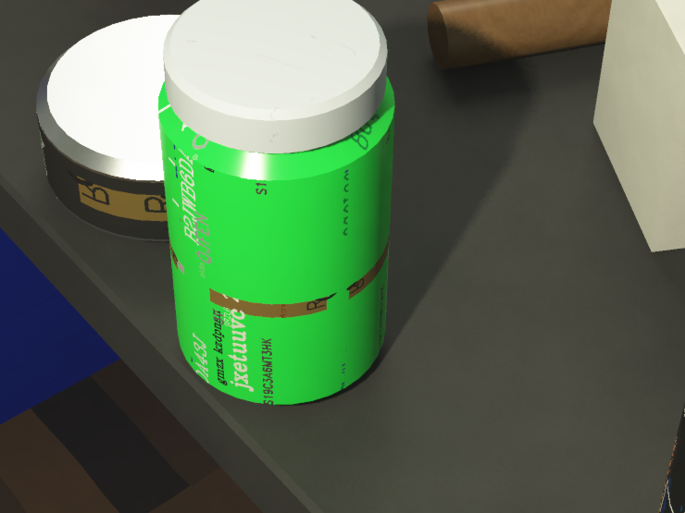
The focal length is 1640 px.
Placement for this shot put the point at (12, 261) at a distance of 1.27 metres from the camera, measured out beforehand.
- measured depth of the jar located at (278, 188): 0.42 metres
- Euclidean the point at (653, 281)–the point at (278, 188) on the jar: 0.16 metres
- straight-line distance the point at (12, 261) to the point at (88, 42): 0.73 metres
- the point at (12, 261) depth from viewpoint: 1.27 metres
